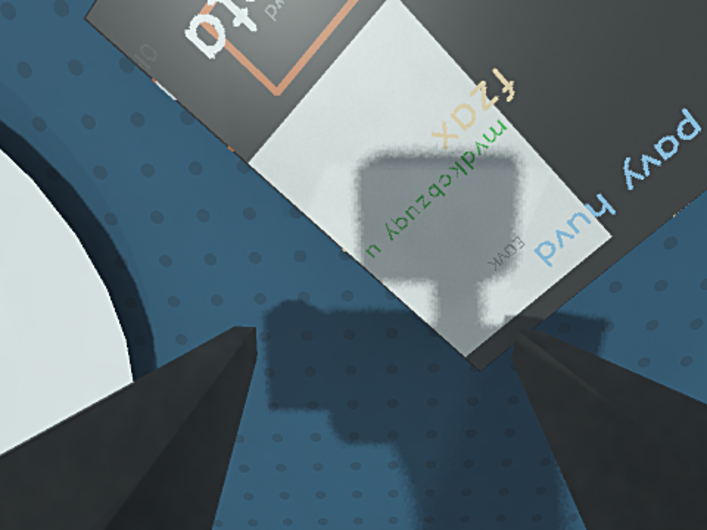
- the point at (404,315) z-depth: 0.168 m
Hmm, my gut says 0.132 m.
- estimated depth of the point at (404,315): 0.168 m
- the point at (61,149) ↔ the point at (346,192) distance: 0.097 m
